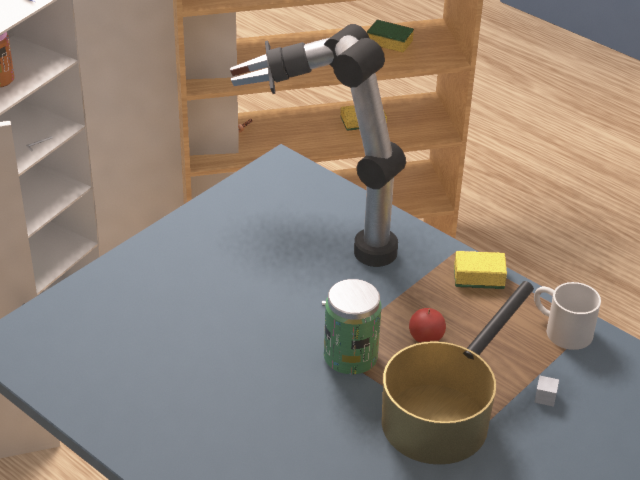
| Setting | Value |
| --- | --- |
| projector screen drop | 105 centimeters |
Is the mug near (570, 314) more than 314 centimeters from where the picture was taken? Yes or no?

no

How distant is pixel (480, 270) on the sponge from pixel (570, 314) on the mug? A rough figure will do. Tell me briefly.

approx 20 centimeters

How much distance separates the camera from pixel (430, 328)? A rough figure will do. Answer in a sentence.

It's 214 centimeters away.

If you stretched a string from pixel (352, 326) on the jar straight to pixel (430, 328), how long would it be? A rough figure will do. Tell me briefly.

Straight line: 16 centimeters.

